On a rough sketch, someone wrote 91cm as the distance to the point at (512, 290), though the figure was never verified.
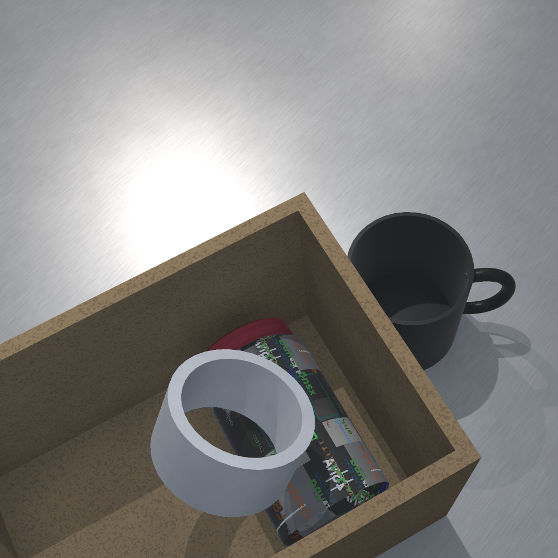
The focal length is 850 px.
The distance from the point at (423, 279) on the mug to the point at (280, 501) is 23cm.
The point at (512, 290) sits 63cm from the camera.
